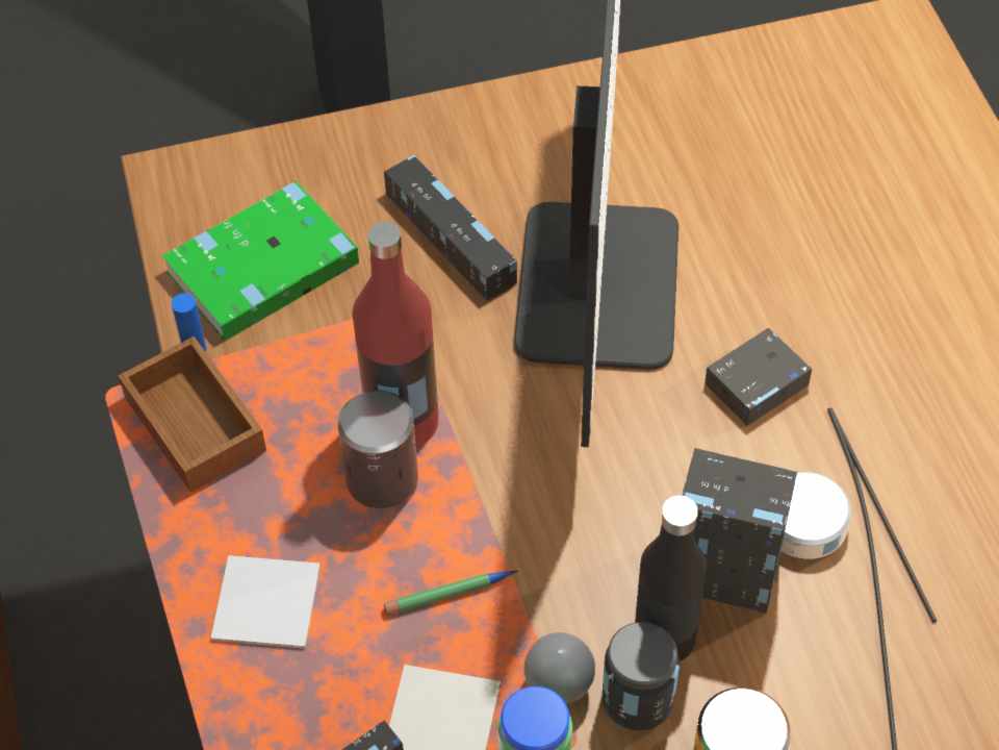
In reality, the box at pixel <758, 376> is 0.3 ft wide.
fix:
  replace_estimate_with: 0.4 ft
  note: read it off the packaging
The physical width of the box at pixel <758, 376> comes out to 0.4 ft.
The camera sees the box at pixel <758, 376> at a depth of 8.5 ft.
